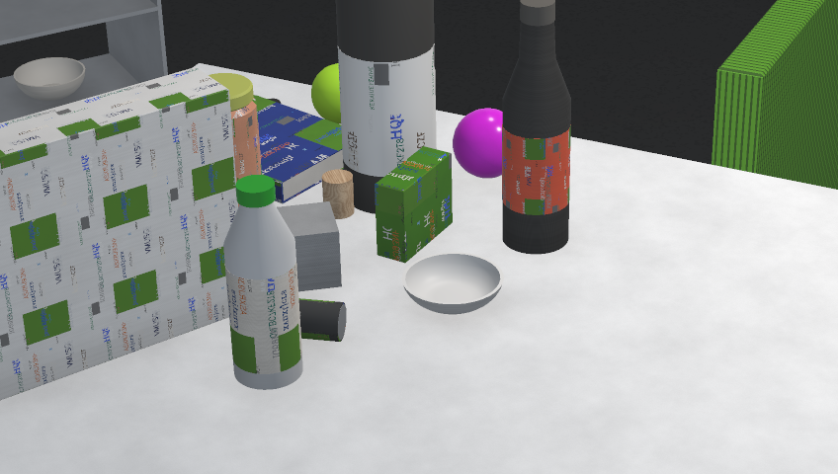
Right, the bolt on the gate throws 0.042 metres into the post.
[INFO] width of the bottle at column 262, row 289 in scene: 0.05 metres.
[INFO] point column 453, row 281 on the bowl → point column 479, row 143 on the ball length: 0.19 metres.
